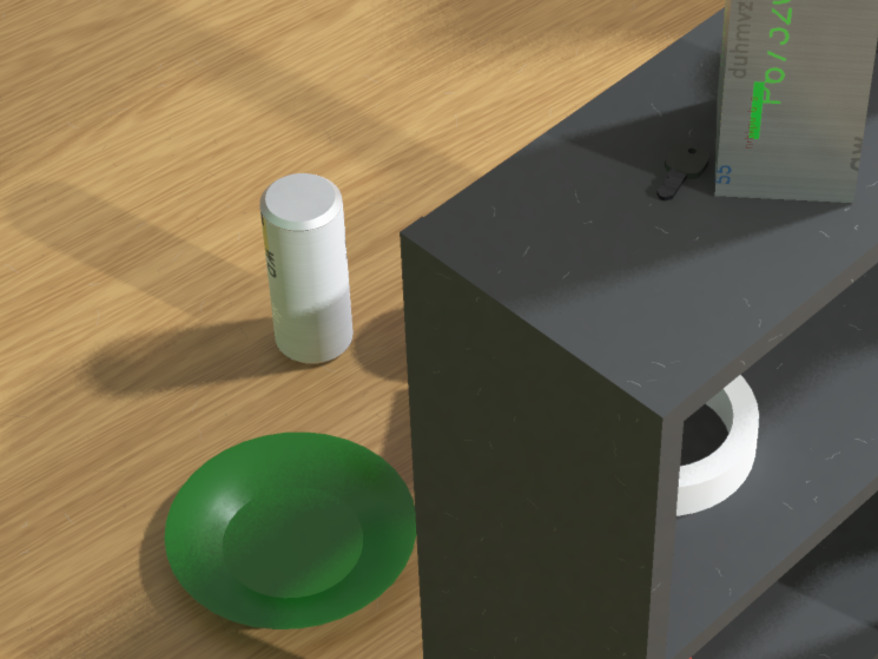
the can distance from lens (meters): 1.53
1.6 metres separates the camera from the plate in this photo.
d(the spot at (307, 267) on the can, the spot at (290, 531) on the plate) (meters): 0.18
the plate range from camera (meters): 1.6
